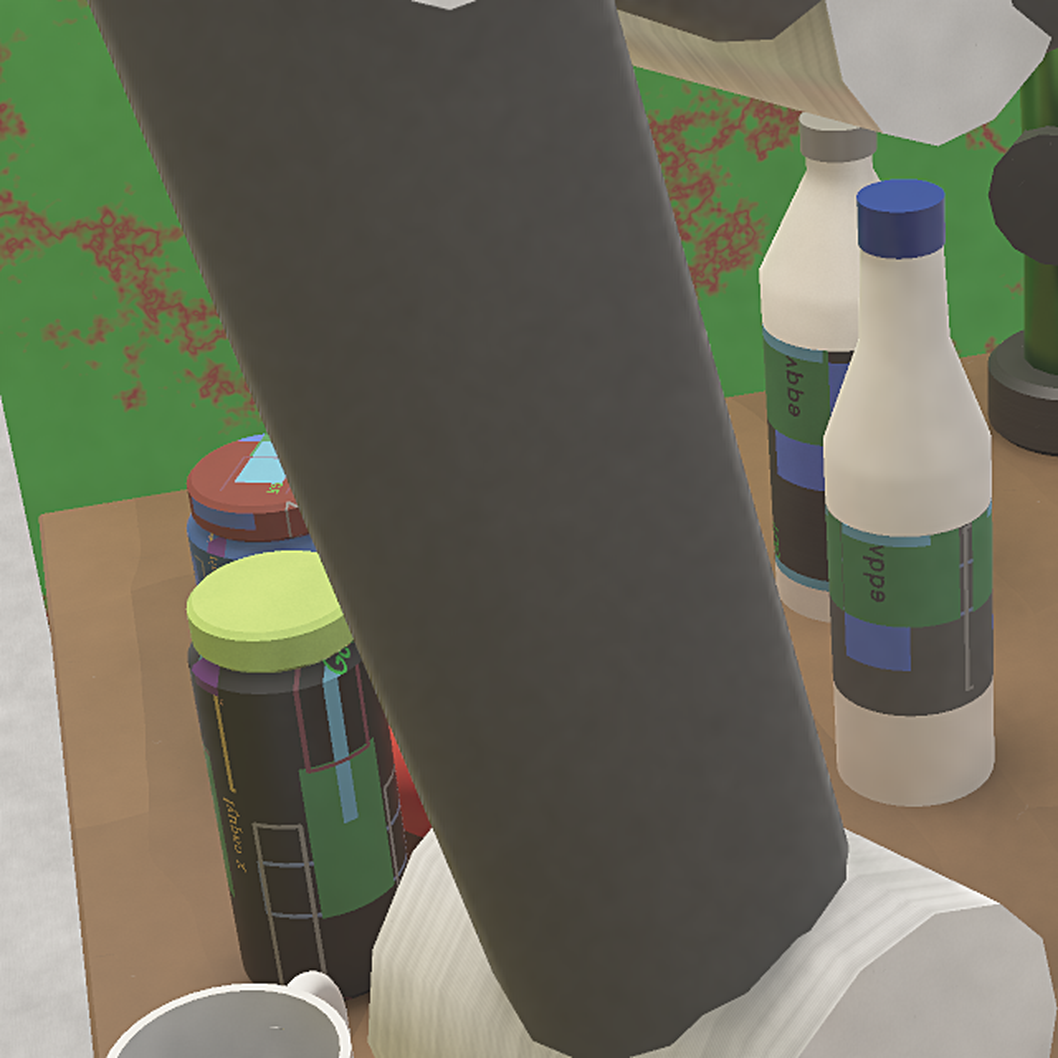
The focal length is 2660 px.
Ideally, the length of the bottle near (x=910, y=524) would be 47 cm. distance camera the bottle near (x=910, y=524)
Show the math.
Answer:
Physical size ≈ 23.6 cm
Edge pixels: (904, 179), (912, 805)
Size in the image = sqrt((912 - 904)^2 + (805 - 179)^2) = 626 px
Distance from the camera = focal length * physical size / size in the image = 2660 * 23.6 / 626 = 100.3 cm
